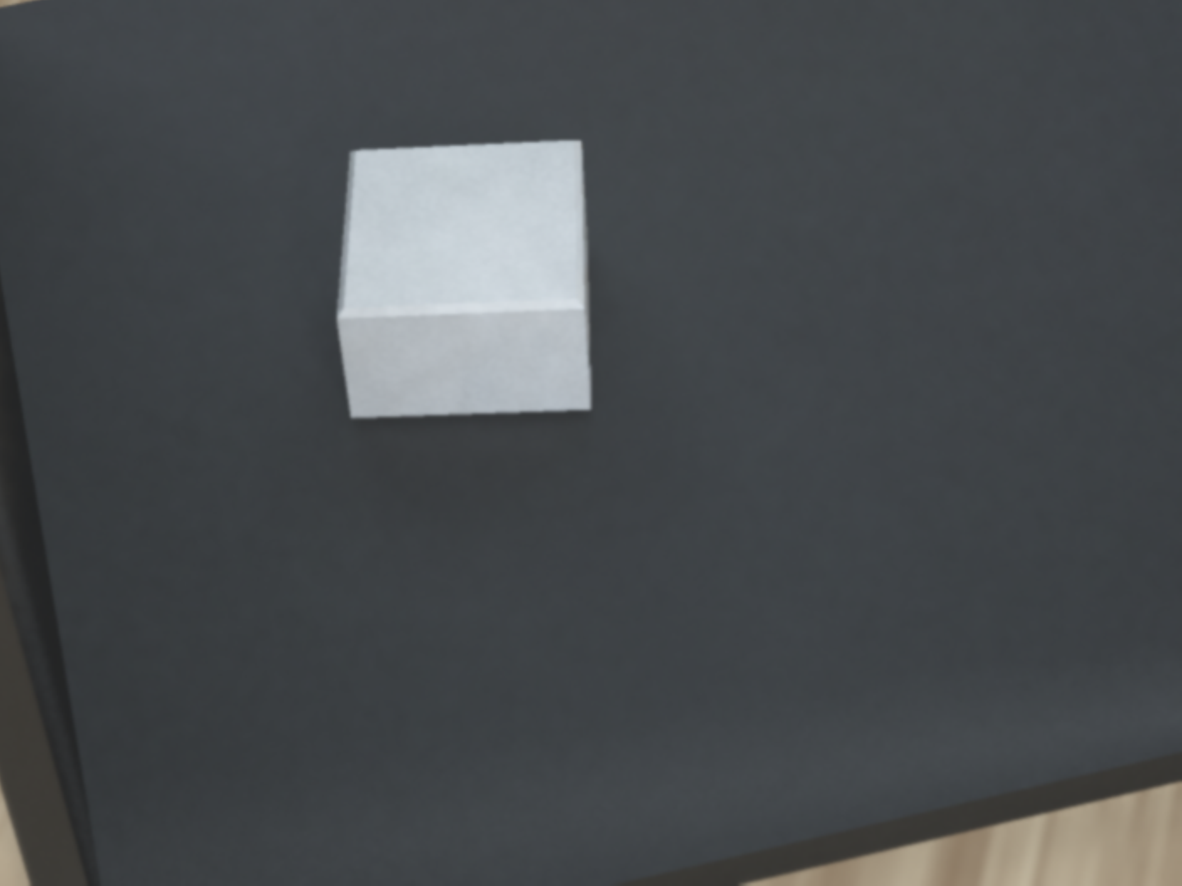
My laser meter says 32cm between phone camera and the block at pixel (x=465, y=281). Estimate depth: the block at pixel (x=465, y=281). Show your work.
Depth = 32.0 cm (given)
No estimate is needed, so the answer is 32.0 cm.
